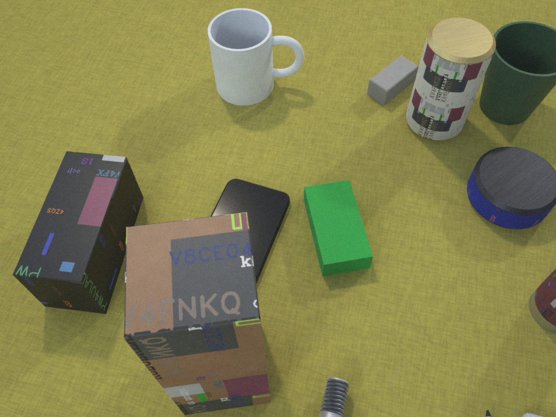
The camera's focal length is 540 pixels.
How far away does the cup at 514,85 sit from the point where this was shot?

approx. 562 millimeters

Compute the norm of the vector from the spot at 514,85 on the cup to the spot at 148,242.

approx. 432 millimeters

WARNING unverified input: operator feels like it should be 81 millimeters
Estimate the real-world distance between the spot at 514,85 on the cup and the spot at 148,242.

approx. 432 millimeters

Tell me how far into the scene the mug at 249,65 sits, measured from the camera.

approx. 593 millimeters

